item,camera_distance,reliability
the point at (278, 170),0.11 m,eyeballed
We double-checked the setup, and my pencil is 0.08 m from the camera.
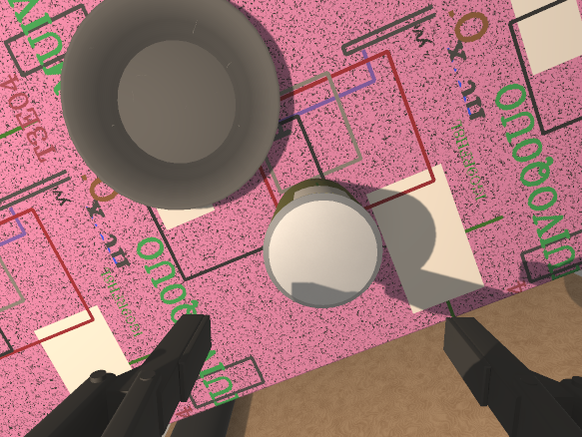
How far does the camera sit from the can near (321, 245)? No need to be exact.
roughly 0.24 m
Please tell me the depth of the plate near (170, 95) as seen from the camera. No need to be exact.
roughly 0.33 m
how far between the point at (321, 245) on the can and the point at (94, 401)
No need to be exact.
roughly 0.15 m
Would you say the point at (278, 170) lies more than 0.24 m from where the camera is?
yes
